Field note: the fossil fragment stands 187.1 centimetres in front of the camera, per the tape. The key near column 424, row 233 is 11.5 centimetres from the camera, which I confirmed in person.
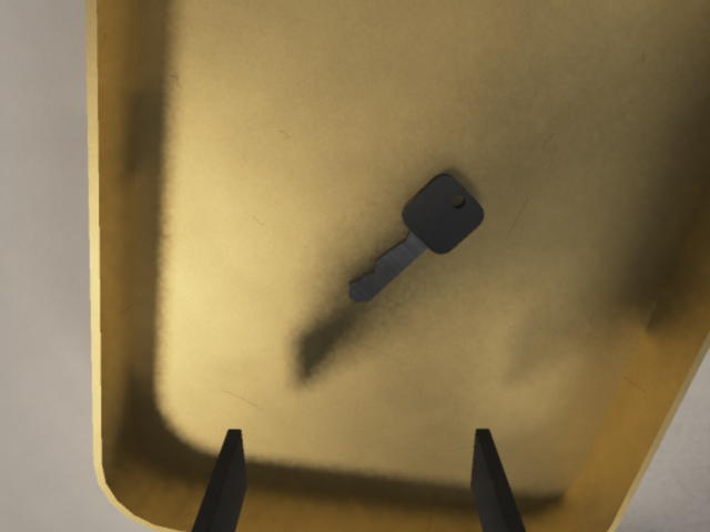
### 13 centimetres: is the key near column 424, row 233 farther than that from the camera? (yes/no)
No

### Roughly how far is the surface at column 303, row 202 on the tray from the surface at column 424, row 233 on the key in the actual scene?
It comes to 2.8 centimetres.

